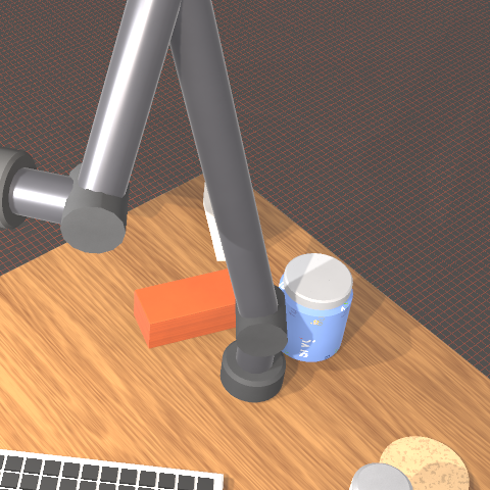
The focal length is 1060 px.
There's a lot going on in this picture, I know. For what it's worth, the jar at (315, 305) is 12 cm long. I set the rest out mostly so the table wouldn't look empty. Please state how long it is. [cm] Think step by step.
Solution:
True size = 12.0 cm (given)
Answer: 12.0 cm
